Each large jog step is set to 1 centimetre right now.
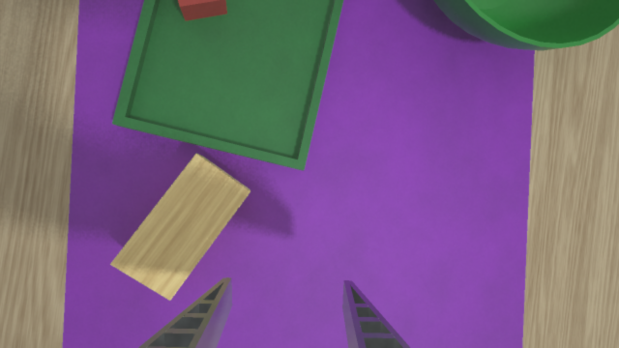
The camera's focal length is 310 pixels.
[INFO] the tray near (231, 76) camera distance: 22 centimetres.
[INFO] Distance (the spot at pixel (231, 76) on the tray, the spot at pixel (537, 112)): 26.3 centimetres.
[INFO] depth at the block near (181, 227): 18.9 centimetres.
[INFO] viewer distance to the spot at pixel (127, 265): 18.3 centimetres.
